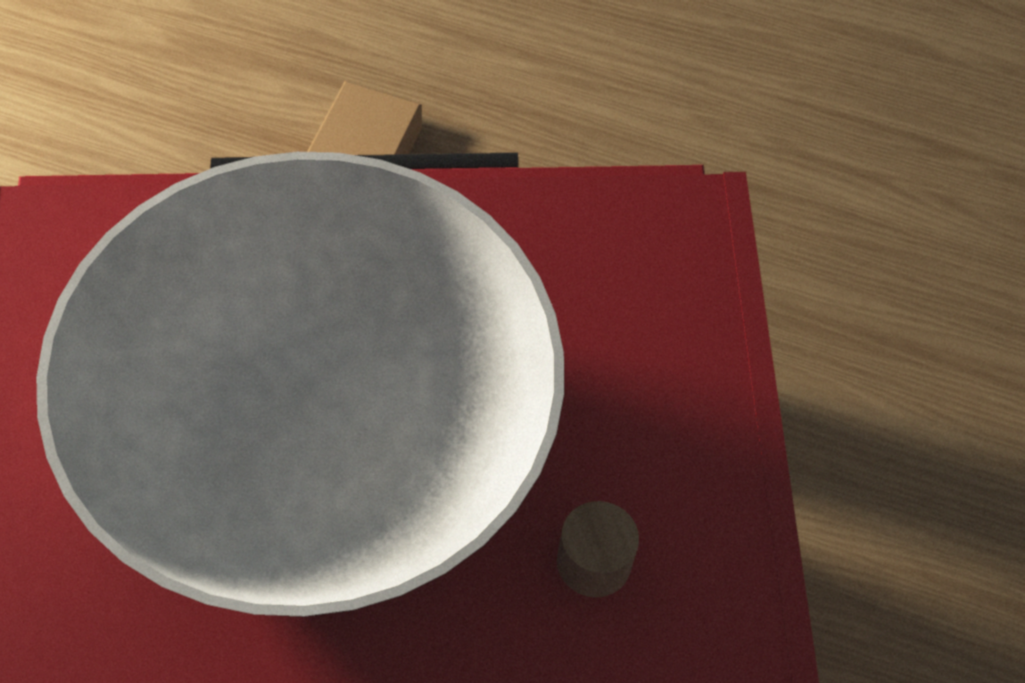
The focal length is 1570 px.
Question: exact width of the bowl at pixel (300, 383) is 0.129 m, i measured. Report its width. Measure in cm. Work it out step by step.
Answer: True span ≈ 12.9 cm, as given
Answer: 12.9 cm
